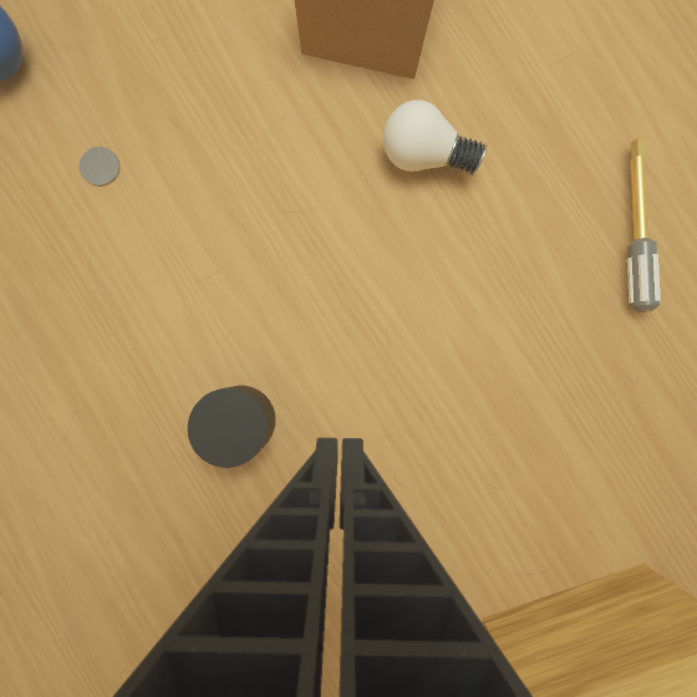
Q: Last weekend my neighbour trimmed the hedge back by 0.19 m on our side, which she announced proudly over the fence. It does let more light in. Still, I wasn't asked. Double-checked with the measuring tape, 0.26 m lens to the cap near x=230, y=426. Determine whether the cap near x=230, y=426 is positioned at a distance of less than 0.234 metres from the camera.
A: no
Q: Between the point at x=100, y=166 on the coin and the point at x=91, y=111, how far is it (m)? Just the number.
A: 0.046
